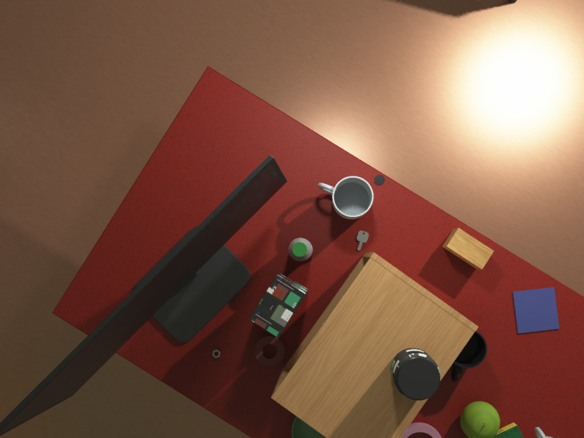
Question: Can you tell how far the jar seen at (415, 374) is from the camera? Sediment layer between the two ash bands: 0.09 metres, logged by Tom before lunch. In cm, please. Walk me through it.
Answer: Physical size ~ 9.2 cm
Endpoints: (396, 355), (433, 393)
Apparent size = sqrt((433 - 396)**2 + (393 - 355)**2) = 53 px
Focal length ~ 760 px
Distance = focal length * physical size / apparent size = 760 * 9.2 / 53 = 131.9 cm
